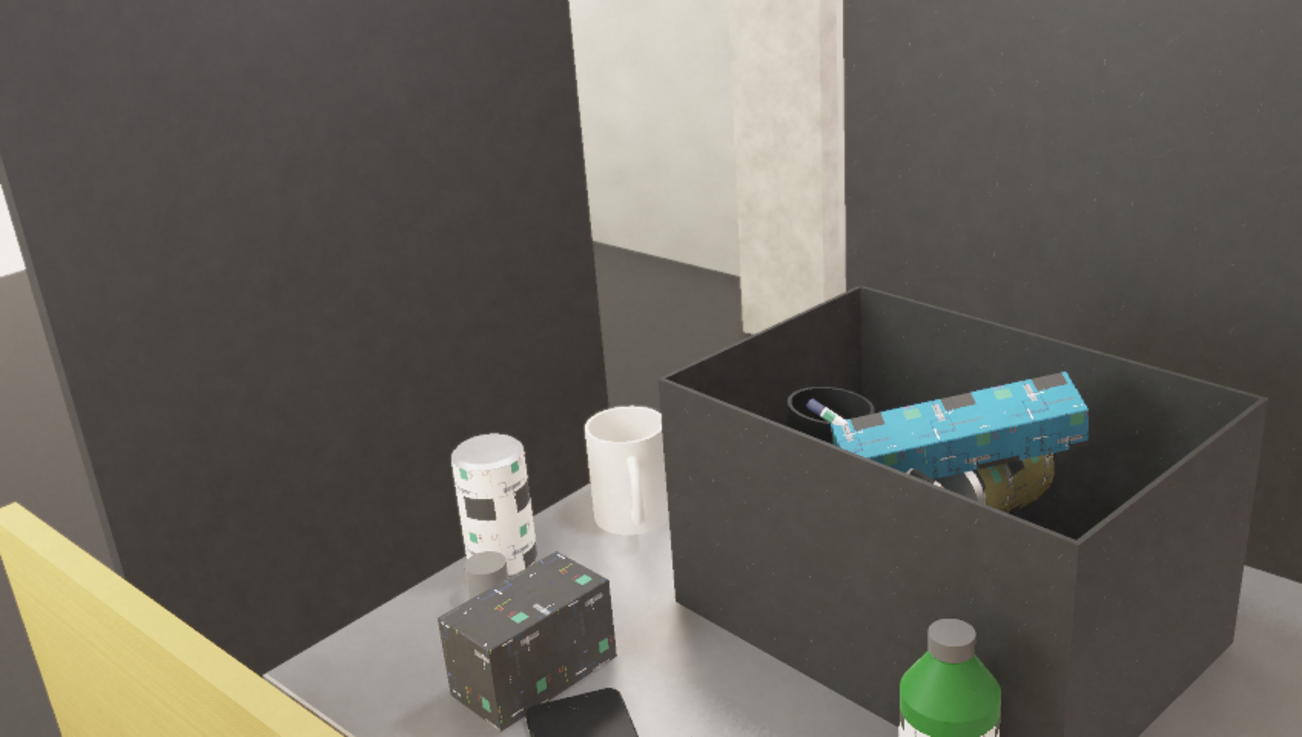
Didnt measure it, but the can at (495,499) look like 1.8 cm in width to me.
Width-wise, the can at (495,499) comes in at 6.3 cm.
